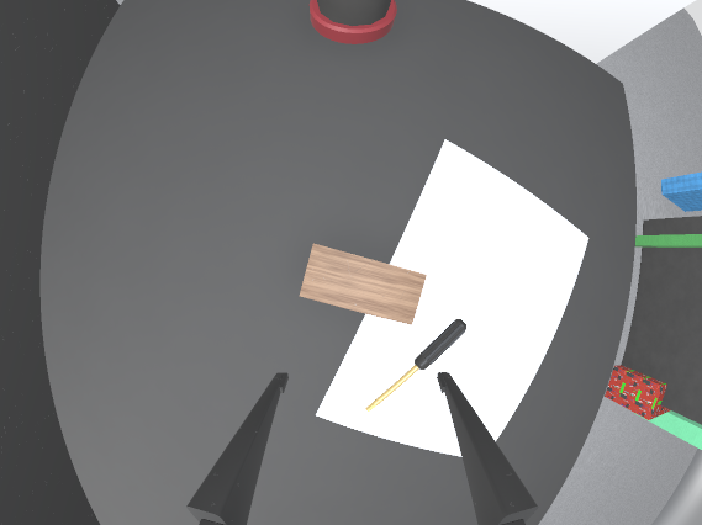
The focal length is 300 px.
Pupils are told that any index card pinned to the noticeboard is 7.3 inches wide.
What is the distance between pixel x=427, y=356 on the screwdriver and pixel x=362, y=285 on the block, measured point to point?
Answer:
Somewhere around 4 inches.
